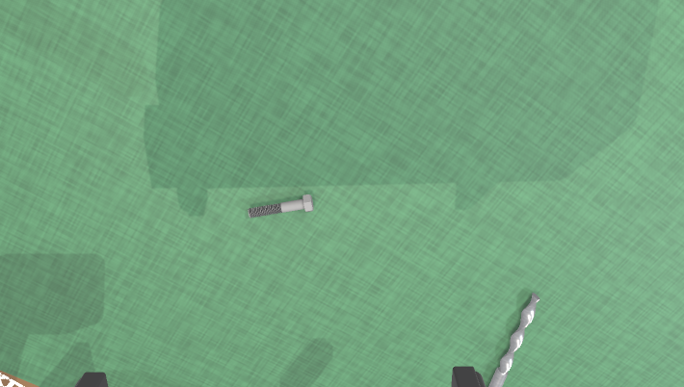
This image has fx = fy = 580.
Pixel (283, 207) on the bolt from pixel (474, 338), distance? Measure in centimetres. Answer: Approximately 10.5 cm.
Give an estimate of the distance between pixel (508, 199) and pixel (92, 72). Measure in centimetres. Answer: Approximately 16.1 cm.
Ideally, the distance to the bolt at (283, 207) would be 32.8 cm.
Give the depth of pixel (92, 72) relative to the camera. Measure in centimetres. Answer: Approximately 20.4 cm.
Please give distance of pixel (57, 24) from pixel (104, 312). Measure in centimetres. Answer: Approximately 11.7 cm.
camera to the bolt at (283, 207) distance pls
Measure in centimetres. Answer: Approximately 22.1 cm.
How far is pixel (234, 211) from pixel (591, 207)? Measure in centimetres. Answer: Approximately 14.1 cm.
